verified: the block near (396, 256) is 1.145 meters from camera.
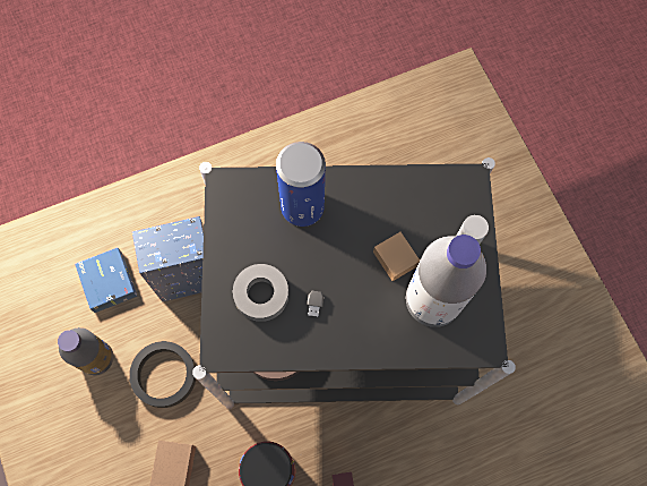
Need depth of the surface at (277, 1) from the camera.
2.726 meters.
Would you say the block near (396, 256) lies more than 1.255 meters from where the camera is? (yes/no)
No.
